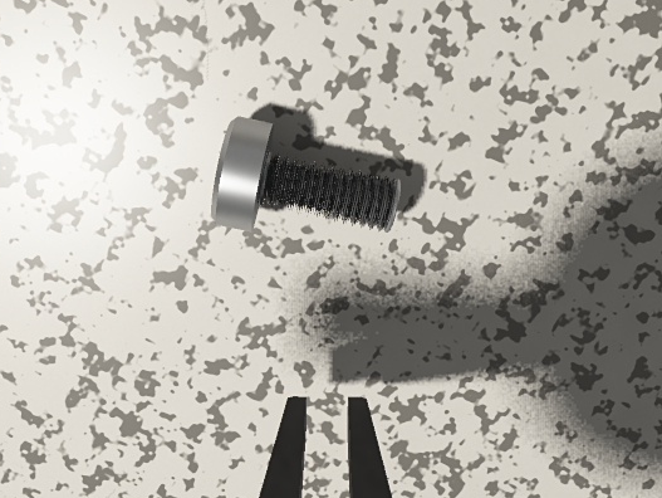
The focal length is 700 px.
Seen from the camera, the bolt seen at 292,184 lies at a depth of 11.7 cm.
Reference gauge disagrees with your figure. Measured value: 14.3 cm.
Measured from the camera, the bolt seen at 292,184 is 14.3 cm away.
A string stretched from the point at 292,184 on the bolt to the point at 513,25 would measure 5.9 cm.
